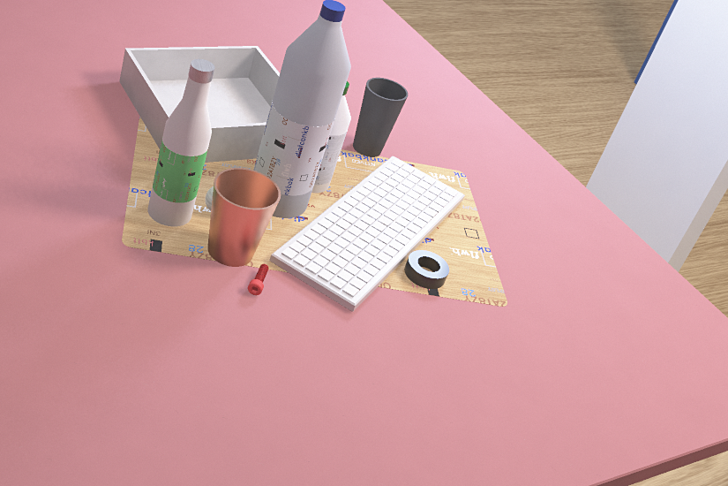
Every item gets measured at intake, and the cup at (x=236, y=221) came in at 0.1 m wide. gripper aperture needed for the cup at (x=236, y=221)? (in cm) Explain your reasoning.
Real span = 10.0 cm (from the question)
There's nothing to calculate: the width is 10.0 cm.
